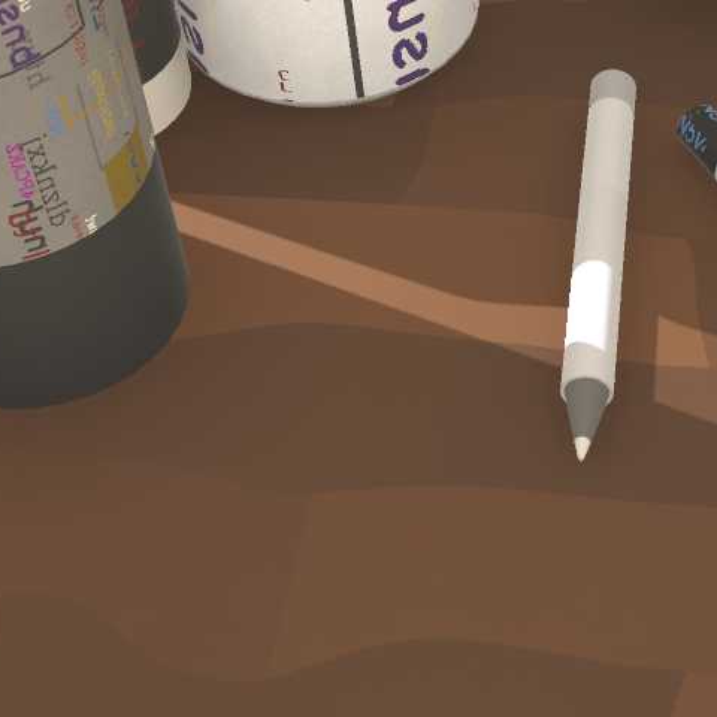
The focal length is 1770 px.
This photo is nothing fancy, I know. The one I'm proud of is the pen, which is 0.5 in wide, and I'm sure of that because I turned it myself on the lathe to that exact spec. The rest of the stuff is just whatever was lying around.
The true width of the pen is 0.5 in.
